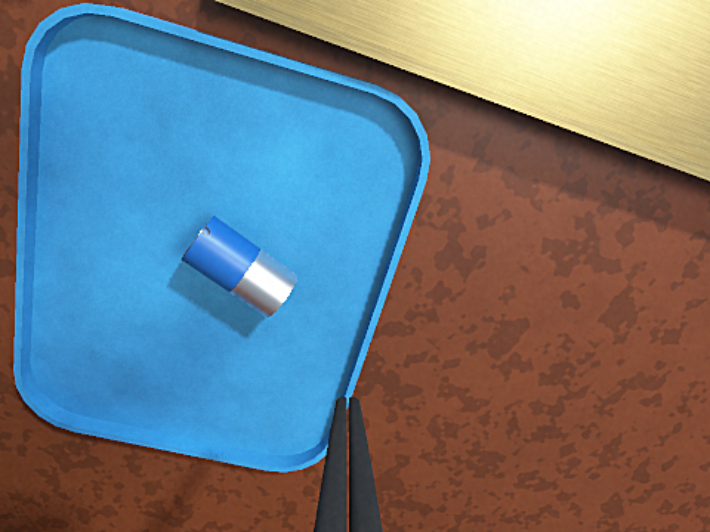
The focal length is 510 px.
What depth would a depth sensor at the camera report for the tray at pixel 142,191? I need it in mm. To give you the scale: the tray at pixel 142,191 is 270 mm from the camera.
From what you told me, 270 mm.
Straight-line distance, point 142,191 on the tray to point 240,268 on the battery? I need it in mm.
69 mm
